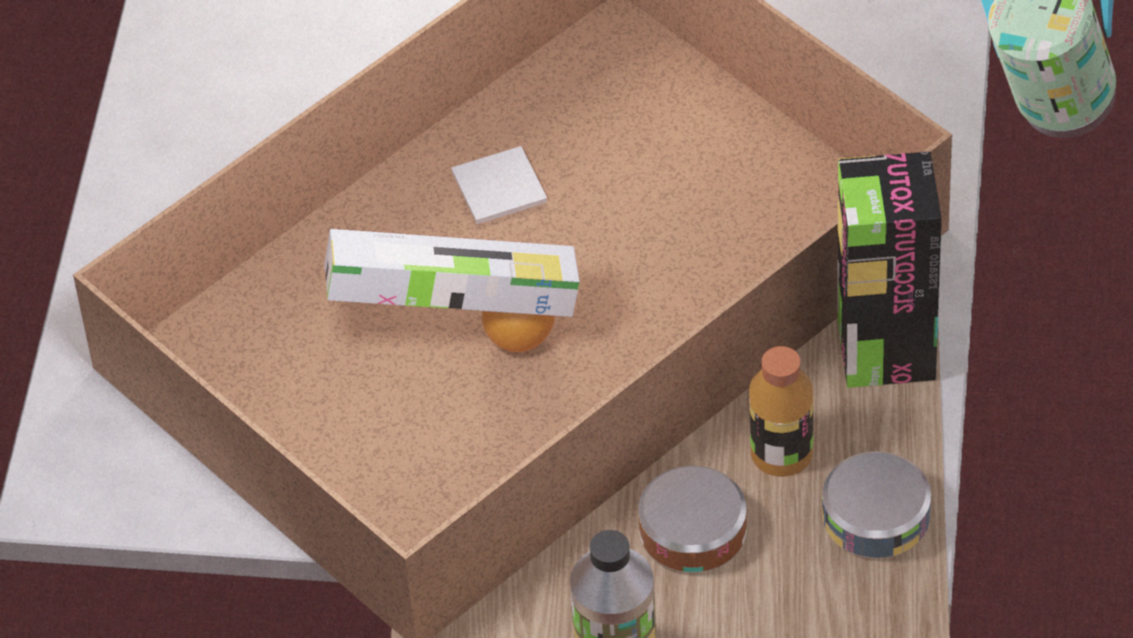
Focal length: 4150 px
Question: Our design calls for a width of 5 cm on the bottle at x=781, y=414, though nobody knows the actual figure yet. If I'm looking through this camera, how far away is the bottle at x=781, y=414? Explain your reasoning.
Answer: Real size ≈ 5.0 cm
Edge pixels: (749, 411), (812, 411)
Size in the image = 812 - 749 = 63 px
Depth = focal length × real size / size in the image = 4150 × 5.0 / 63 = 329.4 cm
